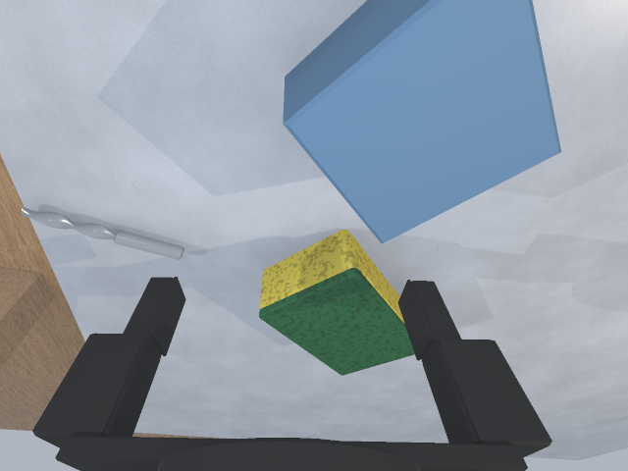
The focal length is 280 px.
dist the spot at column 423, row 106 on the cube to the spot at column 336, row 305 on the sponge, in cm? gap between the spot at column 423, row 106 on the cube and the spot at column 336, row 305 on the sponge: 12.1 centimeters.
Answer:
12.1 centimeters.
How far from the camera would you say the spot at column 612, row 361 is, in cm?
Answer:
Around 33.8 centimeters.
